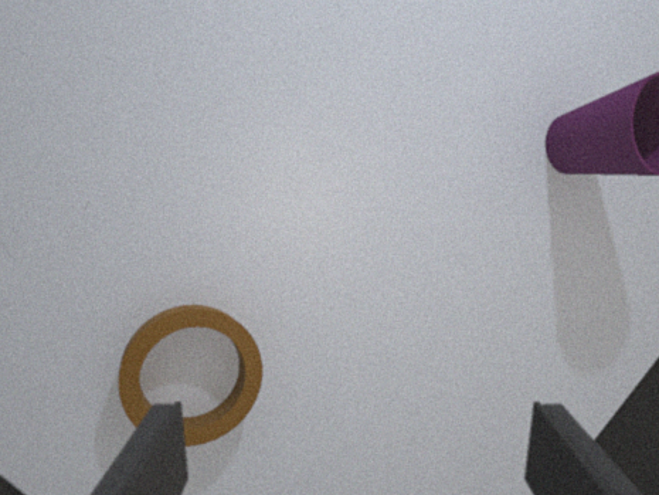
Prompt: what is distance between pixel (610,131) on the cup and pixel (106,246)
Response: ~428mm

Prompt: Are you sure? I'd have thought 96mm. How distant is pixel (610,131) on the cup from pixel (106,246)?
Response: ~428mm

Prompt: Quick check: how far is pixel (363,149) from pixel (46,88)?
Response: ~241mm

